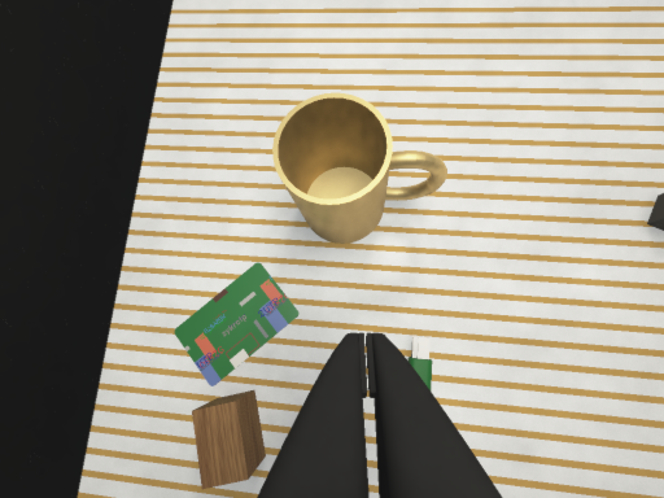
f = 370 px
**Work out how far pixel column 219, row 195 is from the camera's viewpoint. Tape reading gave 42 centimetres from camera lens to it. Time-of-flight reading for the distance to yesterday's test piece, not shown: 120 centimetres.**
It's 42 centimetres.

